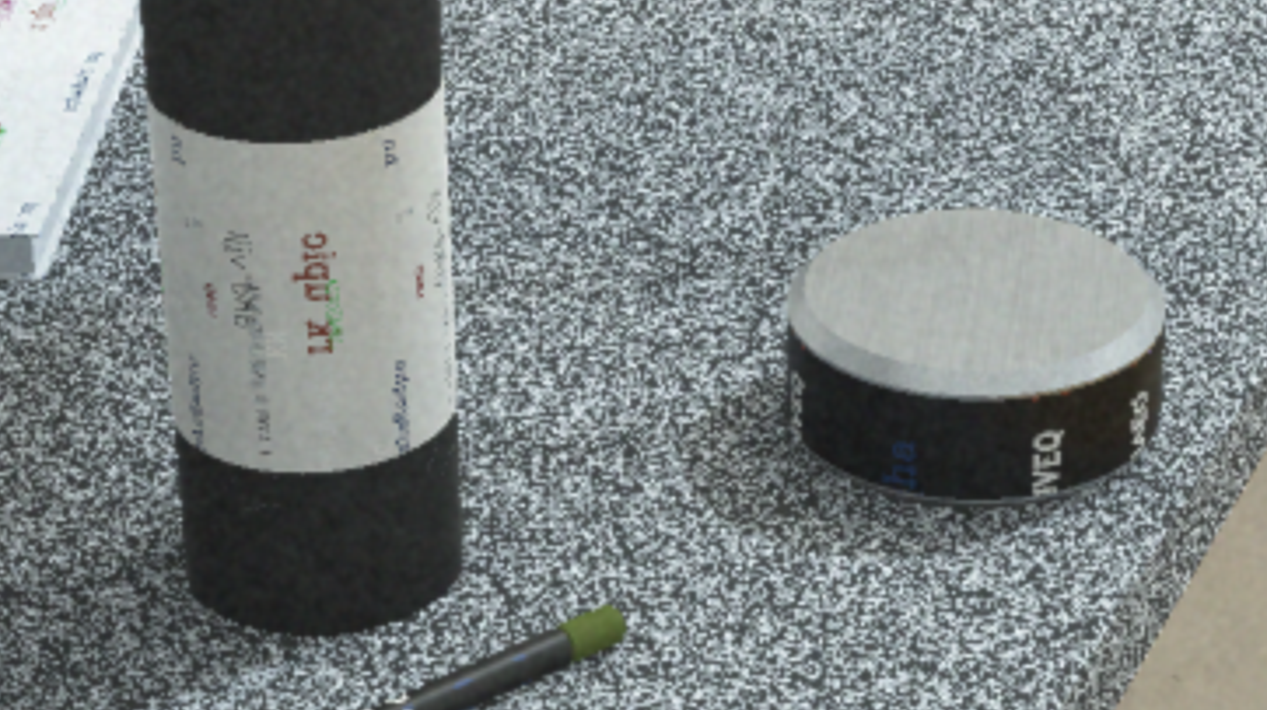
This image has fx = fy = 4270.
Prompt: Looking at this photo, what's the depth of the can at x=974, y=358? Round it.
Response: 92 cm.

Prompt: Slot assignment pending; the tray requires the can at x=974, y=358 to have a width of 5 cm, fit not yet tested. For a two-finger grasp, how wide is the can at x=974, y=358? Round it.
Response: 8 cm.

